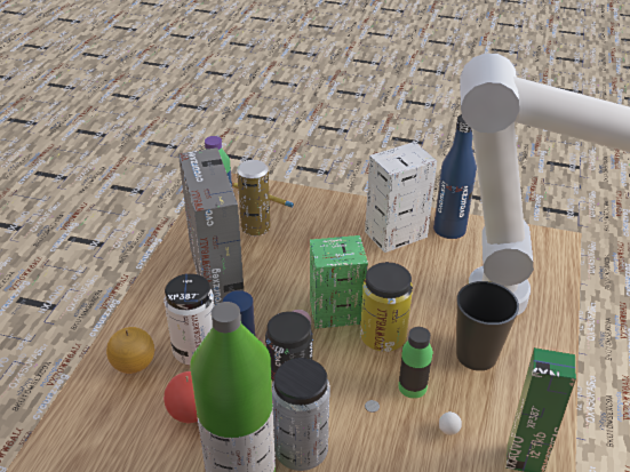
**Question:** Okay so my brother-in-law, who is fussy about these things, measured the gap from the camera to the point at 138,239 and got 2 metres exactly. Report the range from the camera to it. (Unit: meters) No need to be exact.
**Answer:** 2 metres

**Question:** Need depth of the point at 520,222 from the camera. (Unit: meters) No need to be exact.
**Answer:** 0.92 metres

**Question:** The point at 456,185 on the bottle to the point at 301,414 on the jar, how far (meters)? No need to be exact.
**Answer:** 0.44 metres

